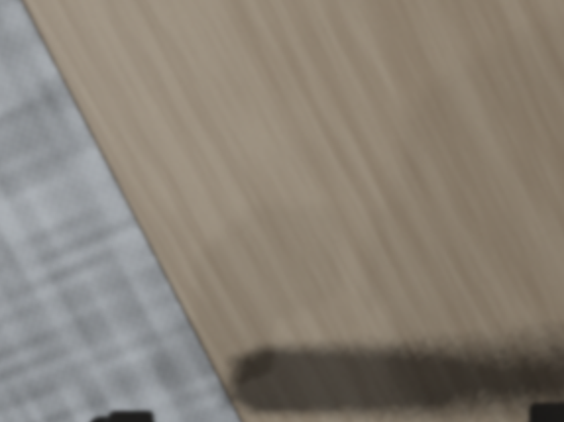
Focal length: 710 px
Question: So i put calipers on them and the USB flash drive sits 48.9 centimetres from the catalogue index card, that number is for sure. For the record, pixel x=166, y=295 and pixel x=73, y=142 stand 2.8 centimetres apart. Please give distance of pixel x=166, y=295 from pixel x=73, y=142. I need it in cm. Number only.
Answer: 2.8

